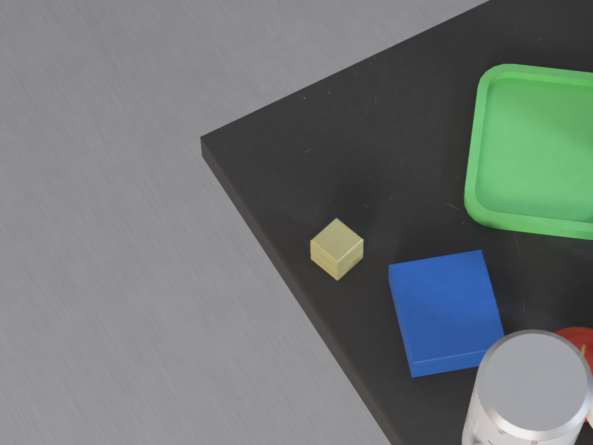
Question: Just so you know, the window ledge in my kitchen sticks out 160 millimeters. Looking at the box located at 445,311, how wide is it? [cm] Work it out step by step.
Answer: Distance from the camera ≈ 143.5 cm
Endpoints: (399, 323), (495, 300)
Apparent size = √((495 − 399)² + (323 − 300)²) = 99 px
Focal length ≈ 2060 px
Physical size = distance from the camera × apparent size / focal length = 143.5 × 99 / 2060 = 6.9 cm
